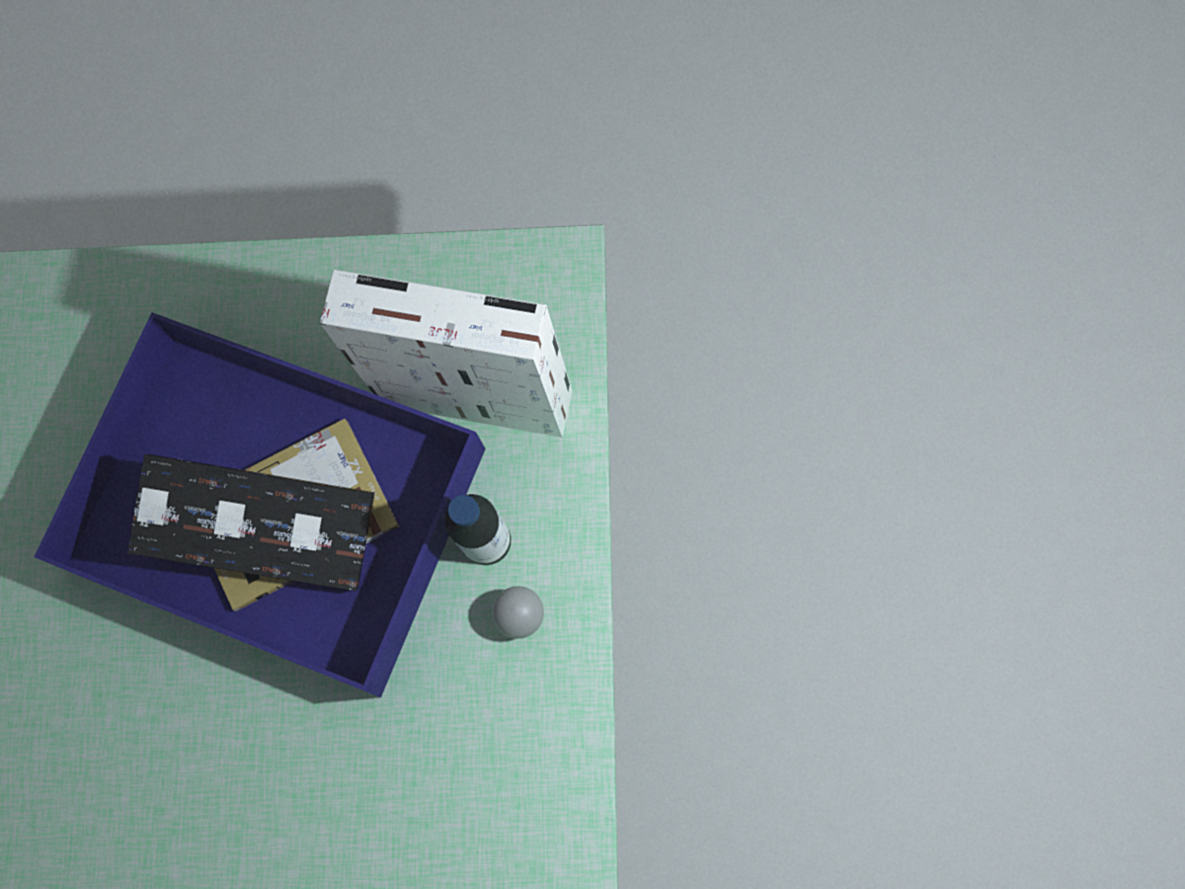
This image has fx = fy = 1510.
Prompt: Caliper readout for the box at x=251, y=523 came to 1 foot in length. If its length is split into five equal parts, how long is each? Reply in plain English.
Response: Going by the figure you gave, it's 0.2 feet.

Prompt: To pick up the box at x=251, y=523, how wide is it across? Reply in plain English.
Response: 0.4 feet

